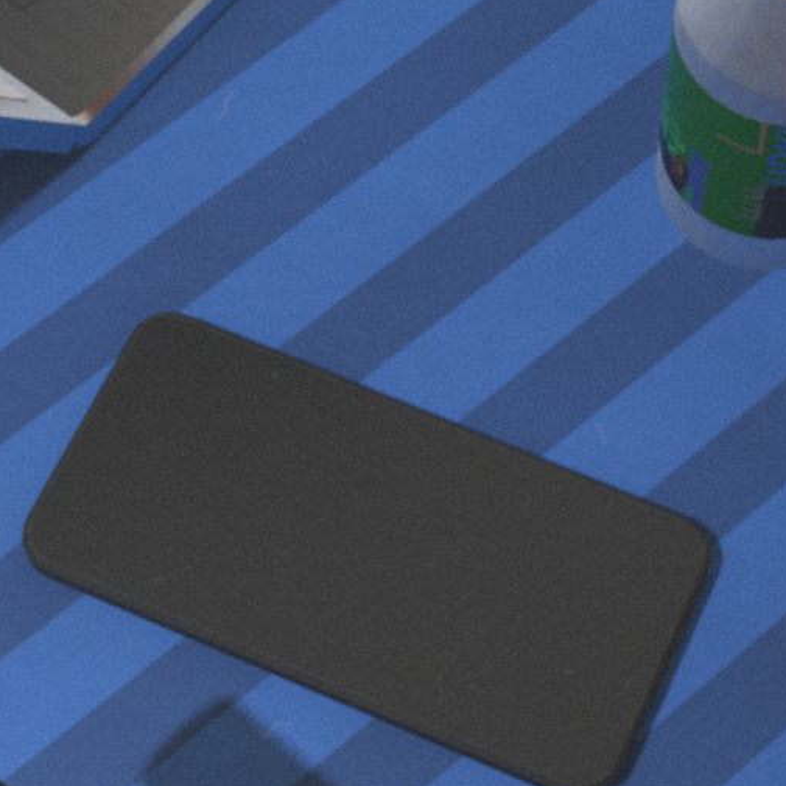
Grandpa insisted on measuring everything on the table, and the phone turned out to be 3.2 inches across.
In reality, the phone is 3.2 inches wide.
